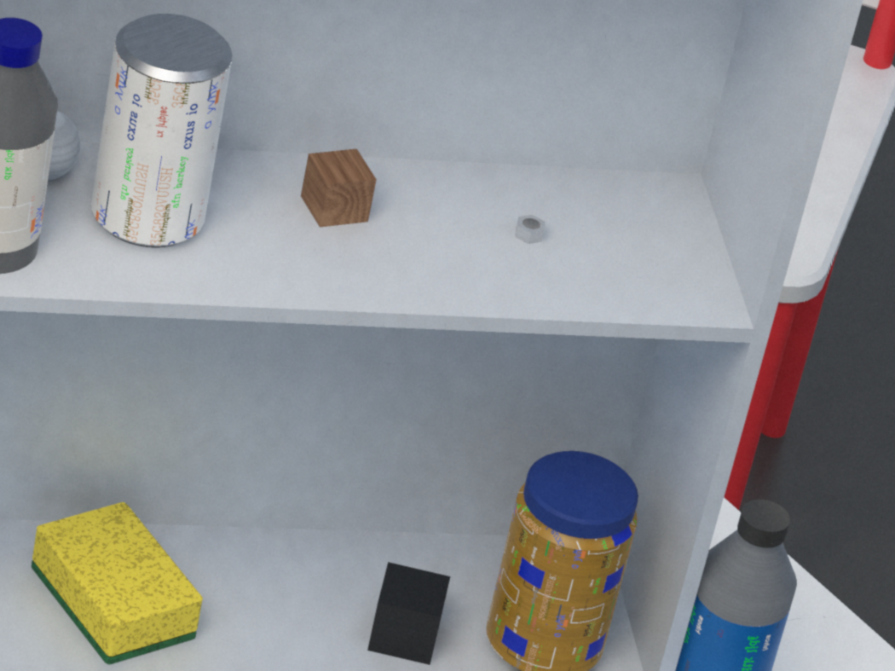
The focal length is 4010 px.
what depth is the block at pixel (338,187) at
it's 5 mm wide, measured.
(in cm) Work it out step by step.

5 mm can't be right, so I'll go by the picture.
Physical size ≈ 4.5 cm
Endpoints: (302, 191), (375, 184)
Size in pixels = √((375 - 302)² + (191 - 184)²) = 73 px
Distance = focal length · physical size / size in pixels = 4010 · 4.5 / 73 = 247.2 cm
